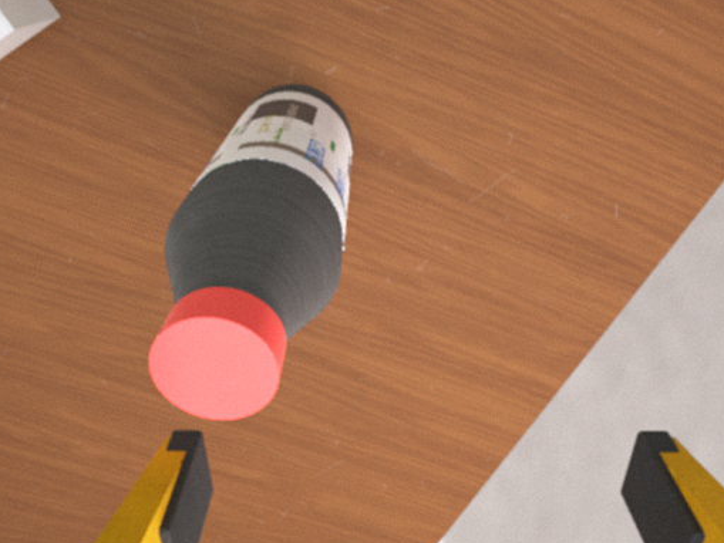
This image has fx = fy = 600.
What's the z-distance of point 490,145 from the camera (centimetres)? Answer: 29 cm
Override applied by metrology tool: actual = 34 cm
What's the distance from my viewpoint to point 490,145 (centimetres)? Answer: 34 cm
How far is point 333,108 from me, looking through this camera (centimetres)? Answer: 31.6 cm
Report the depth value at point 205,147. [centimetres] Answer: 34.2 cm
